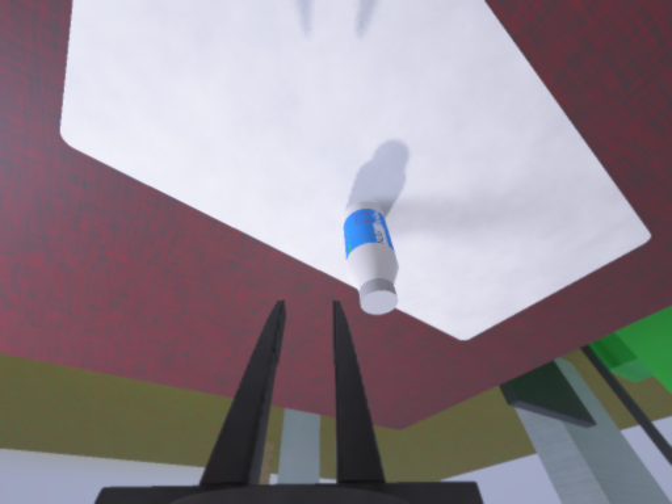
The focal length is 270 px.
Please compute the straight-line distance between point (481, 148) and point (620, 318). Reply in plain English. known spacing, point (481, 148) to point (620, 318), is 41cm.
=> Using the given value, 41cm.
